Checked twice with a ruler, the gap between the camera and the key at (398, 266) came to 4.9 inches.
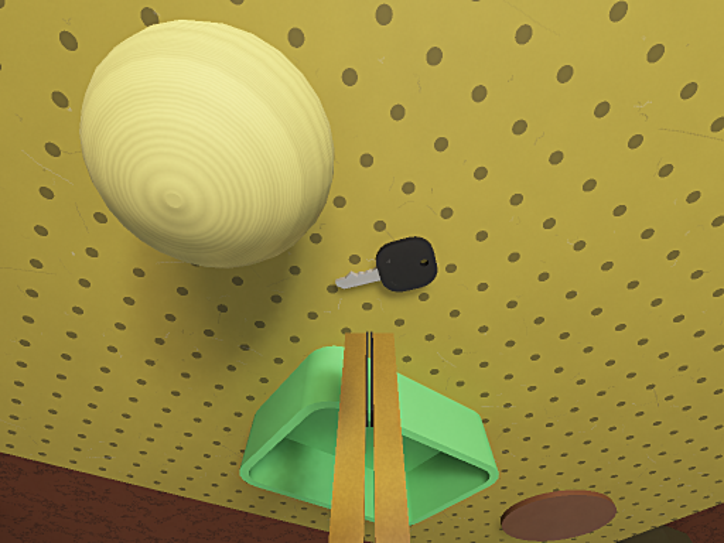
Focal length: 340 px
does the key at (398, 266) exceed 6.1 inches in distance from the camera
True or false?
false

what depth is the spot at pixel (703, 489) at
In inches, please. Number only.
9.1

